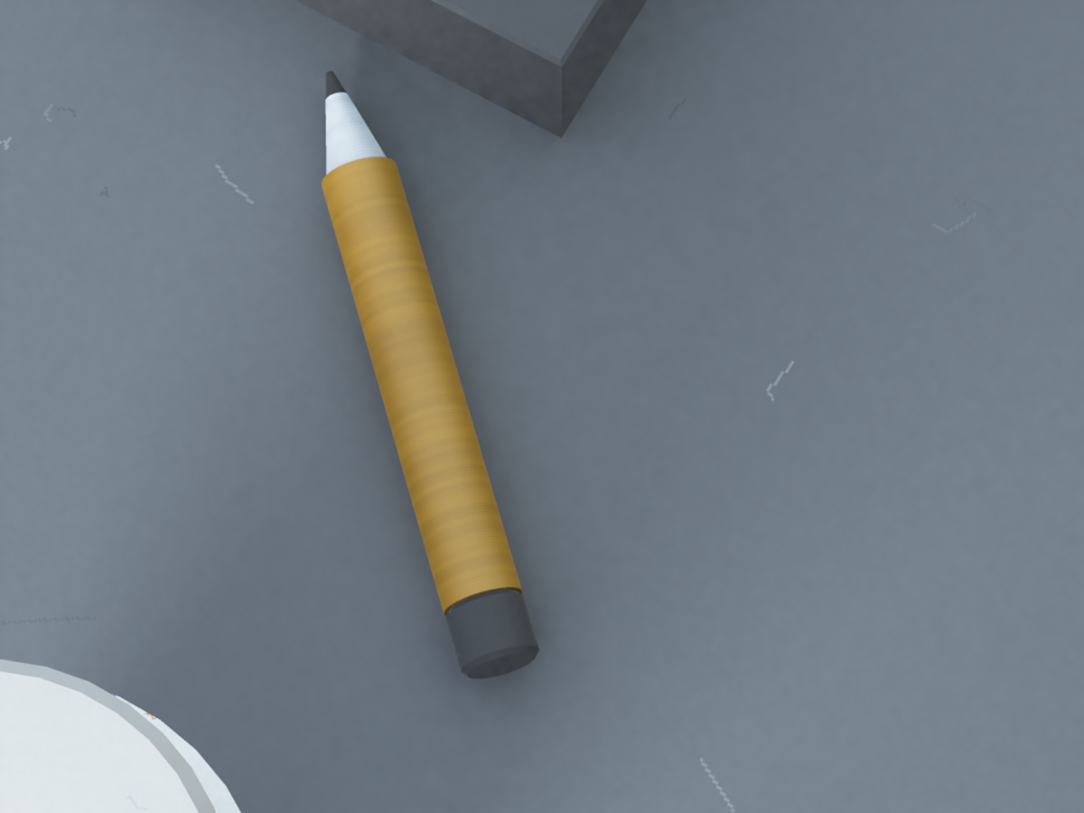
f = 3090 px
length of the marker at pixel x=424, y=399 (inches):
4.6
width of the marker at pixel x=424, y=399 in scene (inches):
0.5
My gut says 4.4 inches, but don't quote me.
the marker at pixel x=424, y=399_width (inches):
0.5
